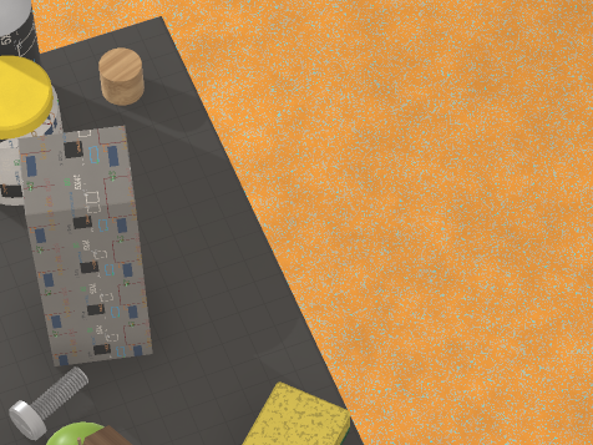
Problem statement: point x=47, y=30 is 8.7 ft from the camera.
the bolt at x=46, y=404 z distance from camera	5.1 ft
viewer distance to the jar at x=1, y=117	5.2 ft
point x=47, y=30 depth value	8.7 ft
